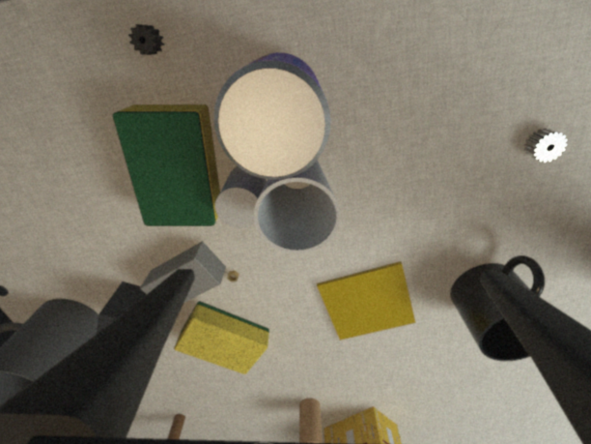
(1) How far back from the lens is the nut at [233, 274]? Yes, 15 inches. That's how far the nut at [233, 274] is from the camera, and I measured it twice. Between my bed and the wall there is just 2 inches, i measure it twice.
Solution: 15 inches.
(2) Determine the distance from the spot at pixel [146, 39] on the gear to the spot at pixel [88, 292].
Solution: Approx. 12.7 inches.
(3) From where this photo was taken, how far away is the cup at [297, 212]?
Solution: Approx. 11.5 inches.
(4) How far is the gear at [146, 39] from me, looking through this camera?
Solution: Approx. 9.7 inches.
